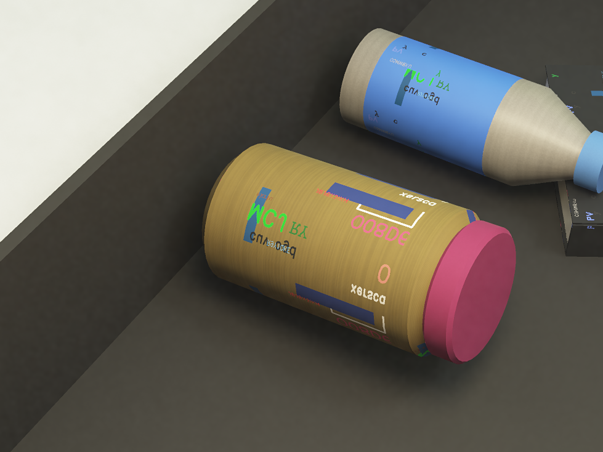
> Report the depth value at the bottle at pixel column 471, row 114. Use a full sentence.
The scene depth at the bottle at pixel column 471, row 114 is 73.8 cm.
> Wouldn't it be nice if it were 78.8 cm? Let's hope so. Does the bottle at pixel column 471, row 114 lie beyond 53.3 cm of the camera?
yes
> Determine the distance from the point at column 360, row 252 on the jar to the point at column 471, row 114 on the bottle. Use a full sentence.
Between the point at column 360, row 252 on the jar and the point at column 471, row 114 on the bottle, the distance is 13.6 cm.
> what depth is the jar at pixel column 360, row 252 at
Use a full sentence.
Measured from the camera, the jar at pixel column 360, row 252 is 63.9 cm away.
